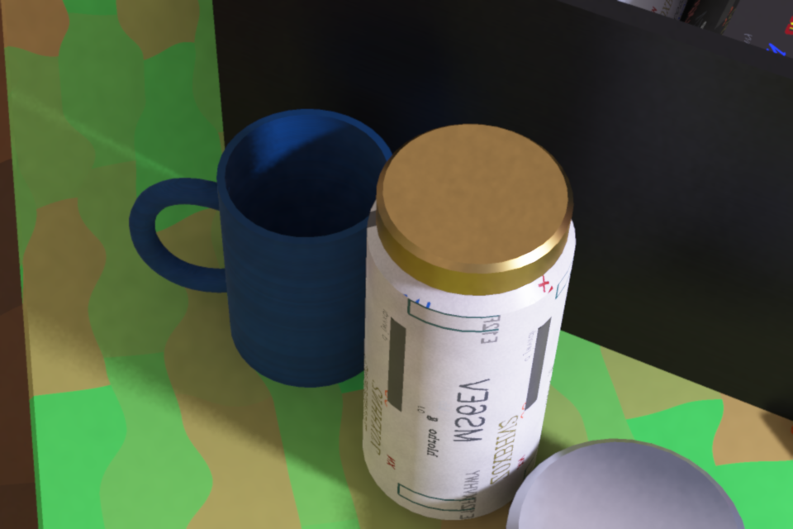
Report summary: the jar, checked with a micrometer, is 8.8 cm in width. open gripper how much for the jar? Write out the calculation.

Physical size ≈ 8.8 cm (as stated)
There's nothing to calculate: the width is 8.8 cm.
